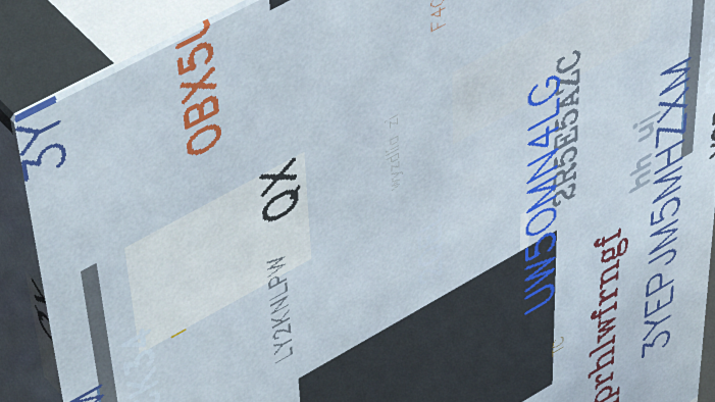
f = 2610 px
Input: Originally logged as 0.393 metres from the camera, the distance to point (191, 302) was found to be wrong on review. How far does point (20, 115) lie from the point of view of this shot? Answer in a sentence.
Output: The camera sees point (20, 115) at a depth of 0.432 metres.
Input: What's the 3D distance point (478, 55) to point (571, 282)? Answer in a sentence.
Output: The 3D distance between point (478, 55) and point (571, 282) comes to 0.083 metres.
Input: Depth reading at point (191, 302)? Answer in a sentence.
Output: Along the camera's viewing axis, point (191, 302) is 0.488 metres out.
